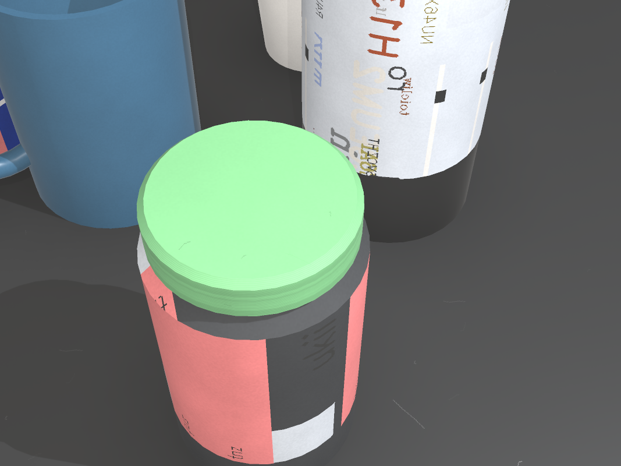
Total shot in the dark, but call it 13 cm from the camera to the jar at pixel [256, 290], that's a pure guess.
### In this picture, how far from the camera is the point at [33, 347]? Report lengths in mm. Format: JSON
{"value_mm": 329}

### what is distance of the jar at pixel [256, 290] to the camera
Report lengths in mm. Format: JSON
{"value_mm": 204}

